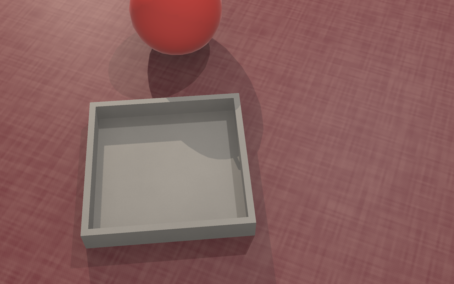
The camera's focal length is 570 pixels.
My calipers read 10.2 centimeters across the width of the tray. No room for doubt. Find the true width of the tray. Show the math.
True size = 10.2 cm (given)
Answer: 10.2 cm
